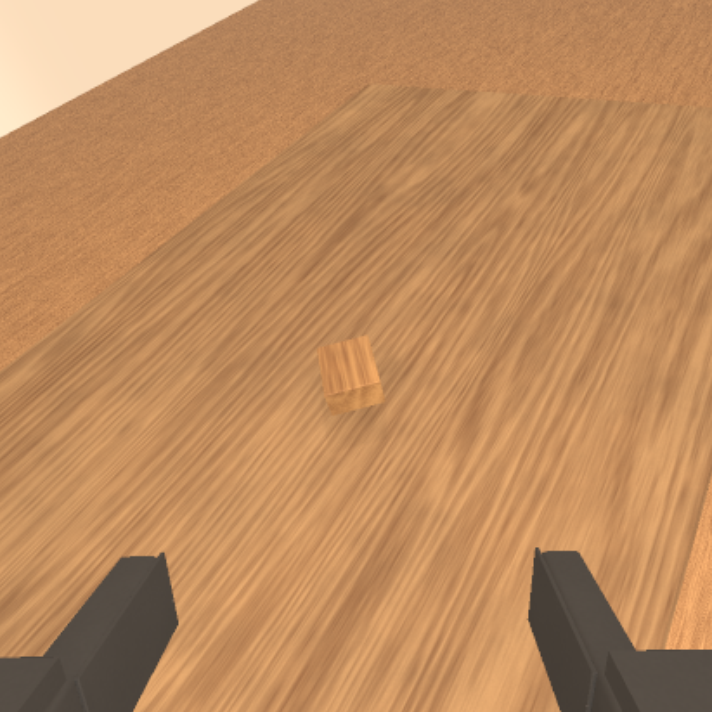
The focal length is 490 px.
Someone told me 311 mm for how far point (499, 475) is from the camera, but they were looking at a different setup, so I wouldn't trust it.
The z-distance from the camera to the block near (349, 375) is 324 mm.
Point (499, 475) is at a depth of 276 mm.
